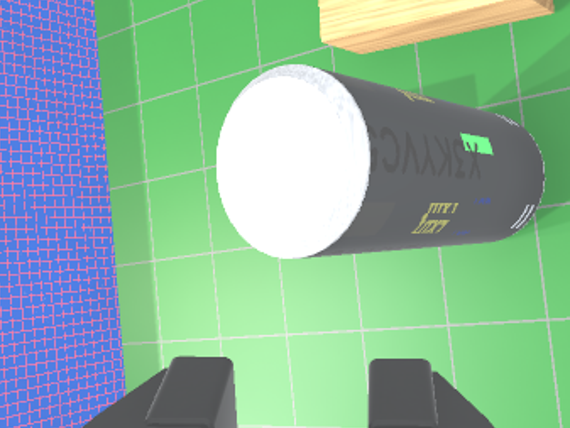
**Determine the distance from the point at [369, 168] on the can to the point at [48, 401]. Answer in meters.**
About 0.607 meters.

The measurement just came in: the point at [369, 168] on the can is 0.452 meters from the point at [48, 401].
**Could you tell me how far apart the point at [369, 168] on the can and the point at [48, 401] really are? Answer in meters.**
0.452 meters.

